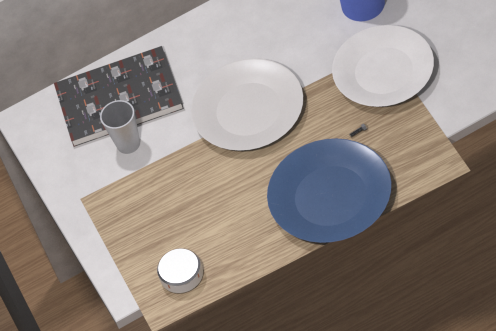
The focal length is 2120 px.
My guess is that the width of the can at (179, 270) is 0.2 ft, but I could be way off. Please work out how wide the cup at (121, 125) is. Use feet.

0.2 ft

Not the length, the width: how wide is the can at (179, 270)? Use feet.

0.3 ft

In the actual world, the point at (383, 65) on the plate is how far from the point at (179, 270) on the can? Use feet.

2 ft

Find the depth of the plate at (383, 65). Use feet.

14 ft

